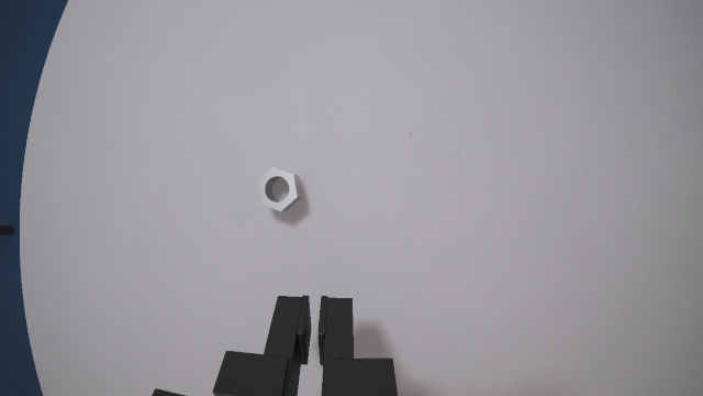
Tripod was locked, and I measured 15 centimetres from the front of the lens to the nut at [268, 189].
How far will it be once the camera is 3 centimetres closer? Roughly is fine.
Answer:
12 centimetres
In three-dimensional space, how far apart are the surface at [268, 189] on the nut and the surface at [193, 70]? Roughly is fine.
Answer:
9 centimetres
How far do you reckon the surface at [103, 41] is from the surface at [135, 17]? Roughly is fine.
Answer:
3 centimetres
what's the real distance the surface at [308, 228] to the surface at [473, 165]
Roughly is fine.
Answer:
8 centimetres
